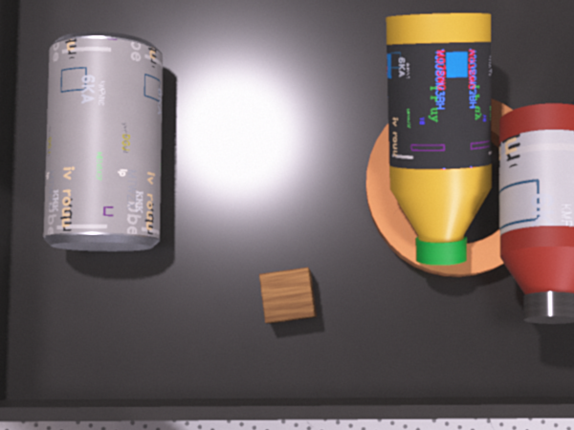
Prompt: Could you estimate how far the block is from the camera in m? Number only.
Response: 0.58

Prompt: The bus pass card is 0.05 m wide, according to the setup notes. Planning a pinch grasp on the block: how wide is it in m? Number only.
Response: 0.03

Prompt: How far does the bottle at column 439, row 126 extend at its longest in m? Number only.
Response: 0.14

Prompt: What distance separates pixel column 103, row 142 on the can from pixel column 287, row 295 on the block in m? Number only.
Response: 0.14

